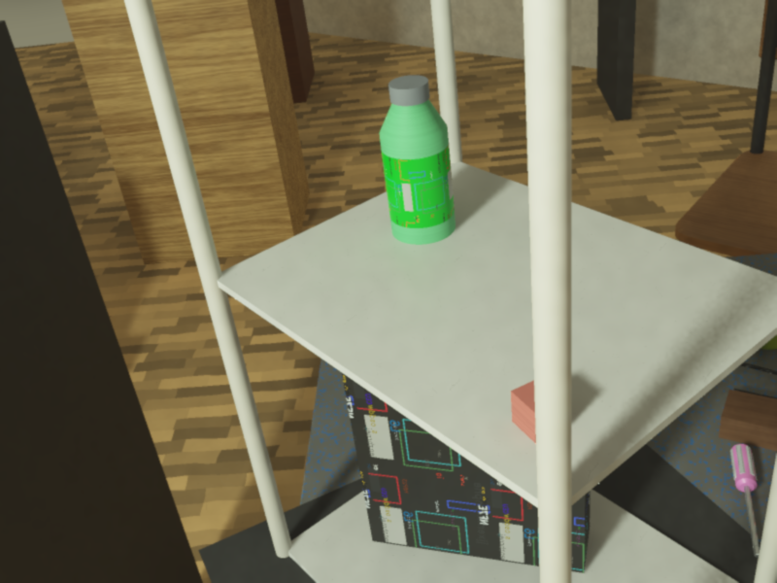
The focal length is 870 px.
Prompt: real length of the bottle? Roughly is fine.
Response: 13 cm

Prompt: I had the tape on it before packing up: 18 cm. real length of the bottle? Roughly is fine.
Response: 18 cm

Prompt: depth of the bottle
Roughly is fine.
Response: 91 cm

